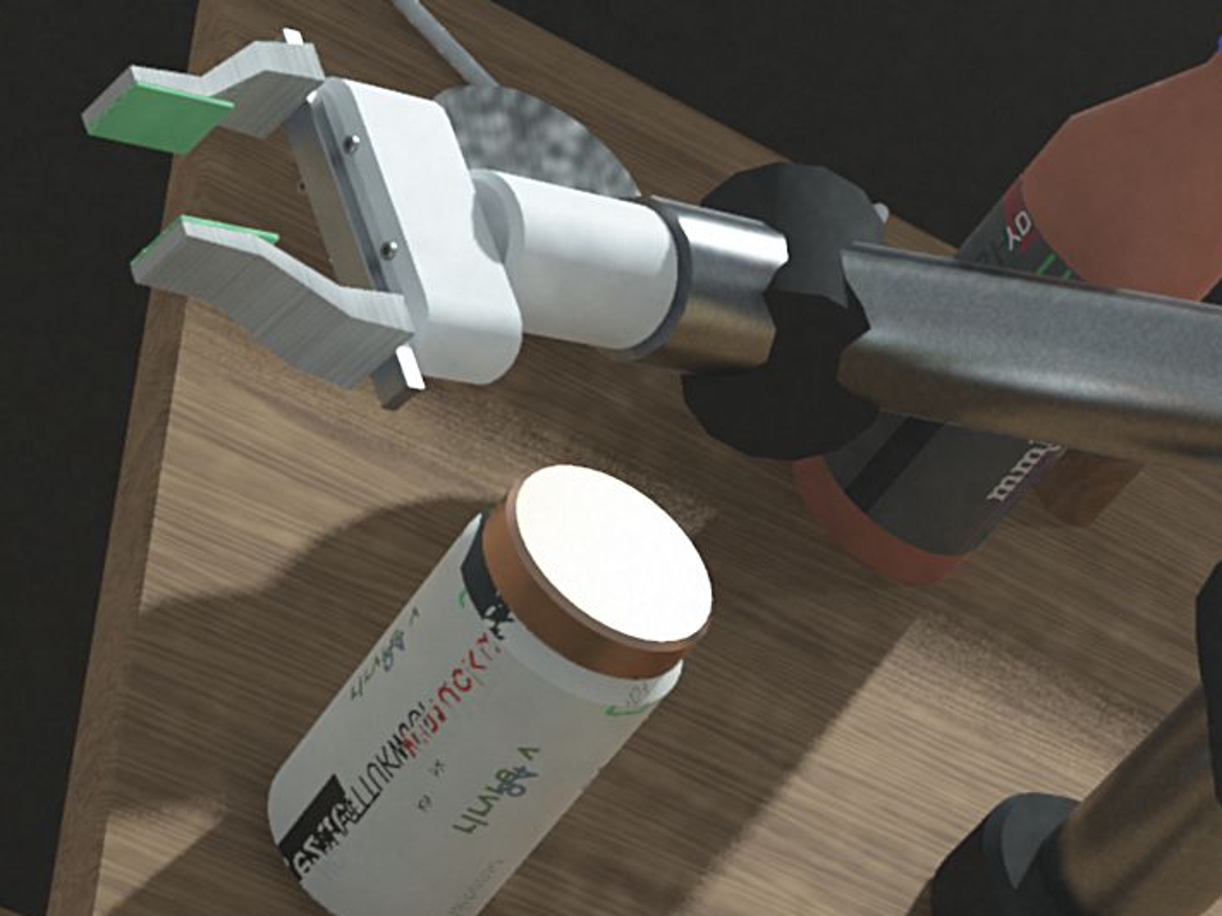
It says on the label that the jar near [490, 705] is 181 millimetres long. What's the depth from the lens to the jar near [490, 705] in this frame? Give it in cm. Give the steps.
Real size = 18.1 cm, as given
Edge pixels: (316, 901), (655, 506)
Size in the image = √((655 − 316)² + (901 − 506)²) = 521 px
Focal length ≈ 3360 px
Depth = focal length × real size / size in the image = 3360 × 18.1 / 521 = 116.7 cm
